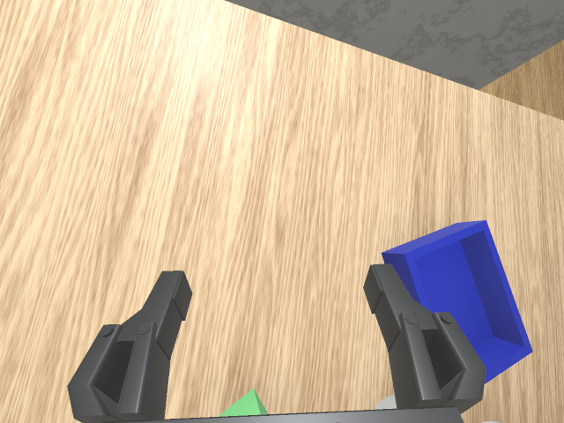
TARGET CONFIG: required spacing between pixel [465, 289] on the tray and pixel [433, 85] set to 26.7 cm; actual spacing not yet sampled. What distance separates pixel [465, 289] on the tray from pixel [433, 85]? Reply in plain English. From pixel [465, 289] on the tray to pixel [433, 85] it is 18.9 cm.
